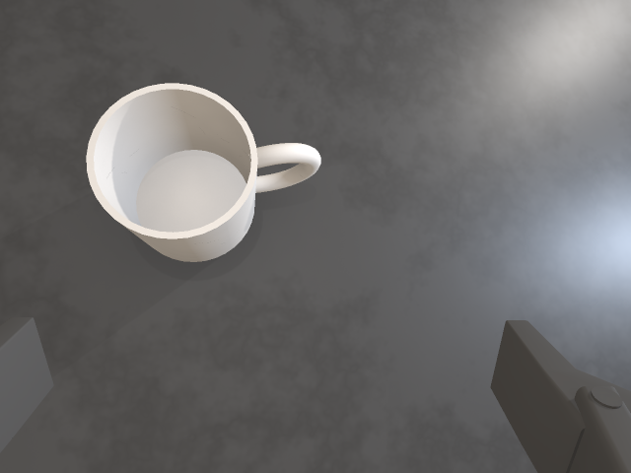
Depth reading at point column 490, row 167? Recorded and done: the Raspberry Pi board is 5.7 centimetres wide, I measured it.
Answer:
30 centimetres.
